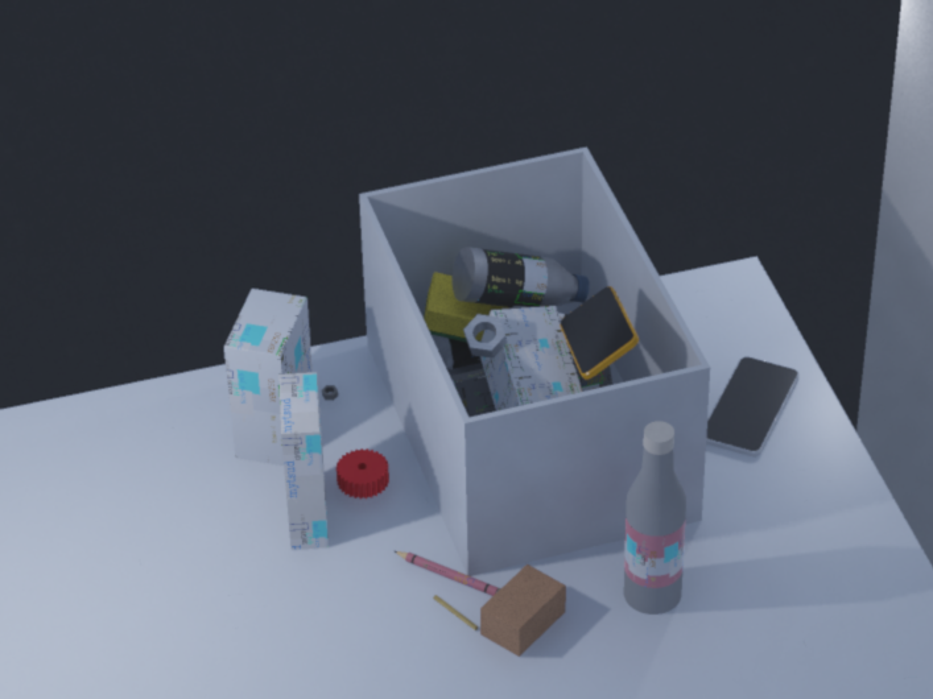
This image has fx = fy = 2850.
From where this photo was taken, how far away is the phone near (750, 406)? 3.15 m
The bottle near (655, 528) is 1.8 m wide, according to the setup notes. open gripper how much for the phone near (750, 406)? 0.07 m
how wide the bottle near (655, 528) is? That 1.8 m doesn't fit this picture. I'd estimate 0.06 m.
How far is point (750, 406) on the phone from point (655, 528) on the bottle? 0.35 m
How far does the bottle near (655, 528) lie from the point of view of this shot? 2.84 m
